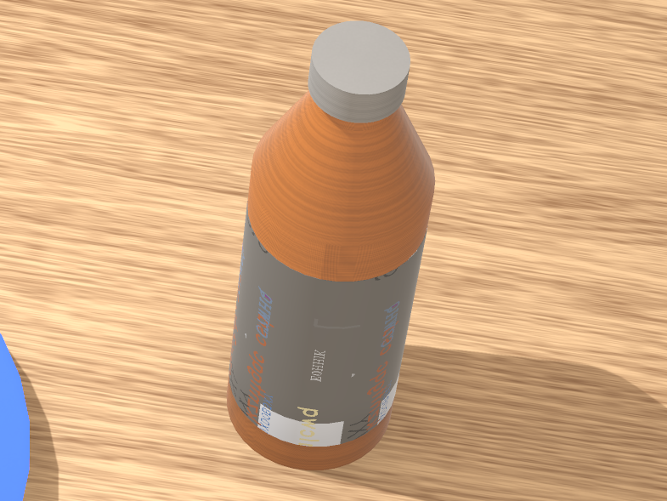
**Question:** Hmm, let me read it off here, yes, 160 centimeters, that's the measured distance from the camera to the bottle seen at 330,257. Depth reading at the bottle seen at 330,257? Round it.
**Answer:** 160 centimeters

